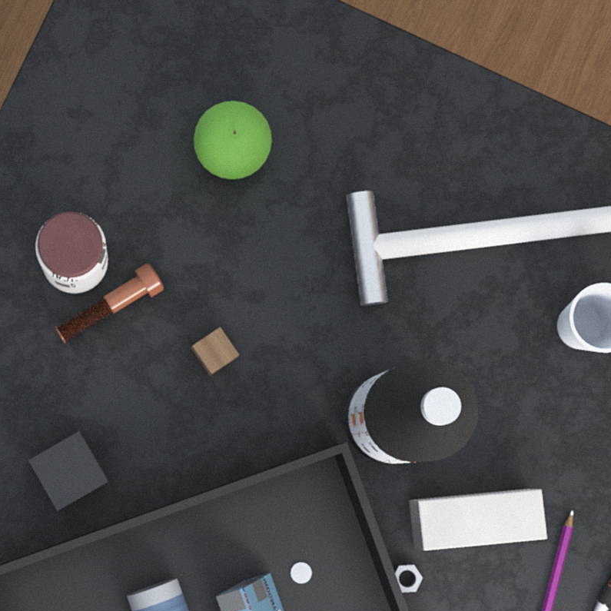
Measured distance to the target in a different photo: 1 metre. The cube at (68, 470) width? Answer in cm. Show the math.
Depth ≈ 168.1 cm
Endpoints: (43, 485), (94, 456)
Span in pixels = √((94 - 43)² + (485 - 456)²) = 59 px
Focal length ≈ 1760 px
Real span = depth × span in pixels / focal length = 168.1 × 59 / 1760 = 5.6 cm
